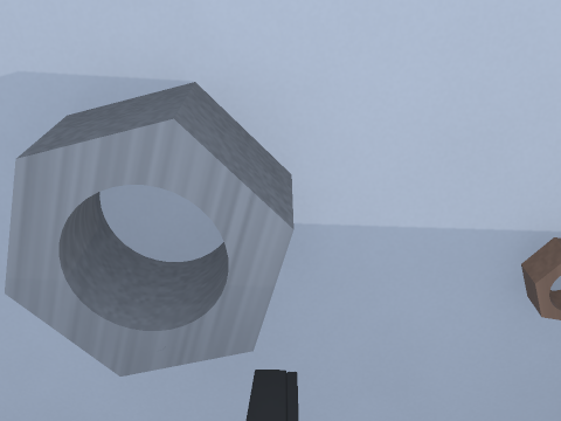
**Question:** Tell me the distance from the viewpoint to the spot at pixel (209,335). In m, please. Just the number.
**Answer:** 0.088

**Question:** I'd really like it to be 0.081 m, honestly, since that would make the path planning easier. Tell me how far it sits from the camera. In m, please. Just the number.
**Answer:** 0.088

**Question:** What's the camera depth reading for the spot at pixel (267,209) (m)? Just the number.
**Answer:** 0.078

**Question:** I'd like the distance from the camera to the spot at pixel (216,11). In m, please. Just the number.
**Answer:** 0.086

